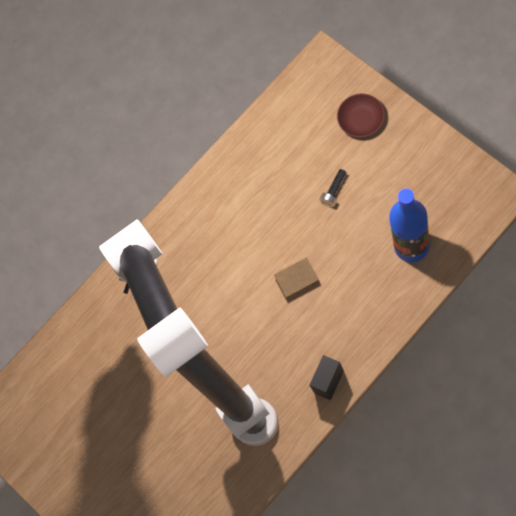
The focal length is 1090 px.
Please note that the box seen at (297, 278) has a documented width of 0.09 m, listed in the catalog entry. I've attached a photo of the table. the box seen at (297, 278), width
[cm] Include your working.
True size ≈ 9.0 cm (from the question)
There's nothing to calculate: the width is 9.0 cm.
